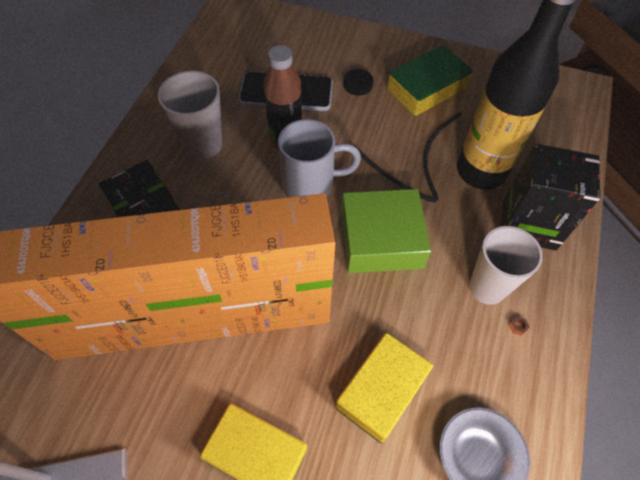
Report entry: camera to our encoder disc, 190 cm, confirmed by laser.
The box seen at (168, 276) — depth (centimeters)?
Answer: 48.6 cm.
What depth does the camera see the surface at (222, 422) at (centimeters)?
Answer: 55.7 cm.
